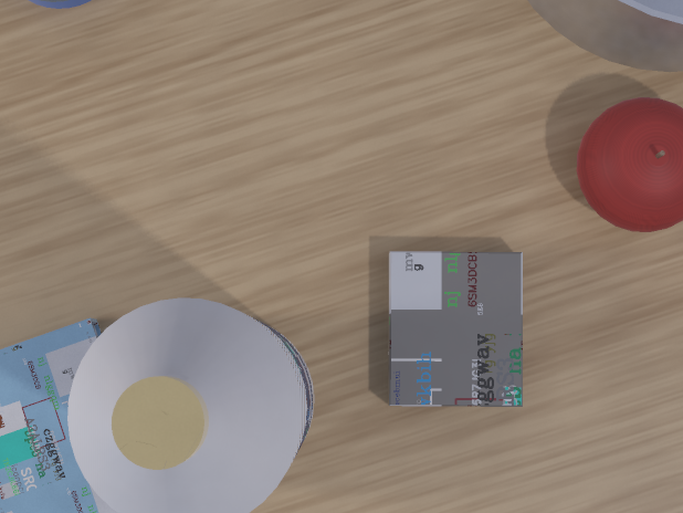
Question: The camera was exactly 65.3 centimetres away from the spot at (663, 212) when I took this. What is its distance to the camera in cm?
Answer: 65.3 centimetres

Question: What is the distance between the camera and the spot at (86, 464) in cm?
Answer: 48 centimetres

